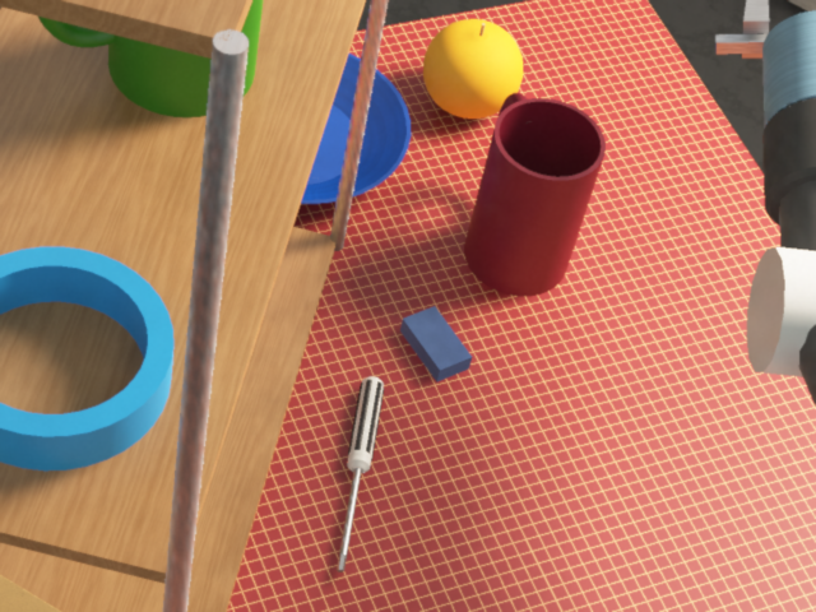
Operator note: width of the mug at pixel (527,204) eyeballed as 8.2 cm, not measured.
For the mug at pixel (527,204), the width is 6.9 cm.
